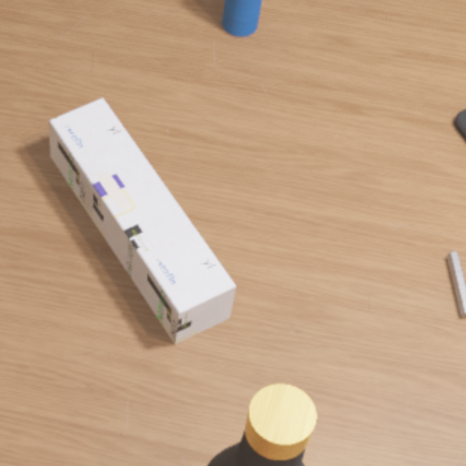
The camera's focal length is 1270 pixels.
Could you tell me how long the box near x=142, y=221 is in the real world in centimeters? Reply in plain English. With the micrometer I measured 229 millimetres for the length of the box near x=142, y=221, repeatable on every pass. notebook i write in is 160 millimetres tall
It's 22.9 cm long.
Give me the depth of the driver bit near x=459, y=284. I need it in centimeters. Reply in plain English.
It's 107.5 cm away.
